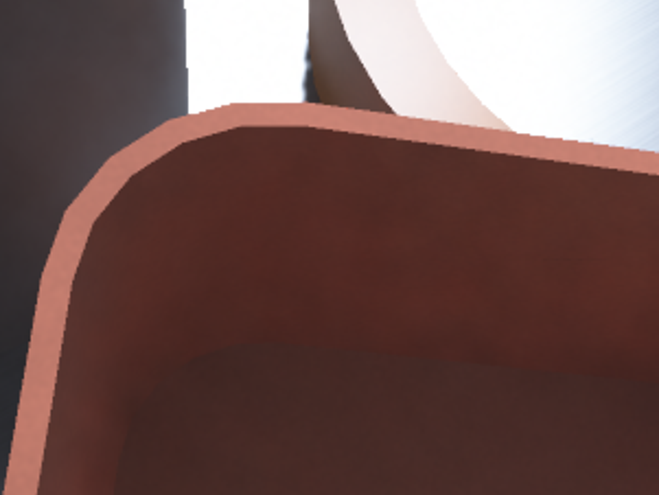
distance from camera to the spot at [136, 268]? about 5.3 inches
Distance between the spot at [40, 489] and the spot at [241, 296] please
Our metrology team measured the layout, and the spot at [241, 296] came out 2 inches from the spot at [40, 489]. 2 inches
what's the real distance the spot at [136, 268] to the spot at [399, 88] about 1.7 inches
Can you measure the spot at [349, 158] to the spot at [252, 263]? about 1 inch
